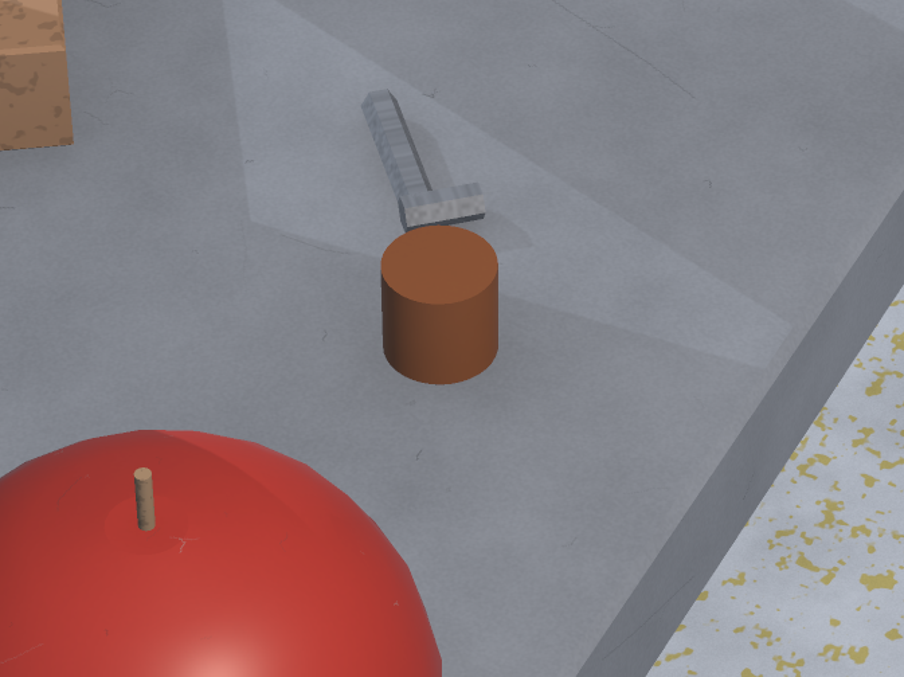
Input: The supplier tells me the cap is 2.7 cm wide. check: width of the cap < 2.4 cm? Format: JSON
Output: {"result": false}
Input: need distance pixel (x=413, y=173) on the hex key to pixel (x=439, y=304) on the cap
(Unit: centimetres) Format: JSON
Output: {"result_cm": 7}
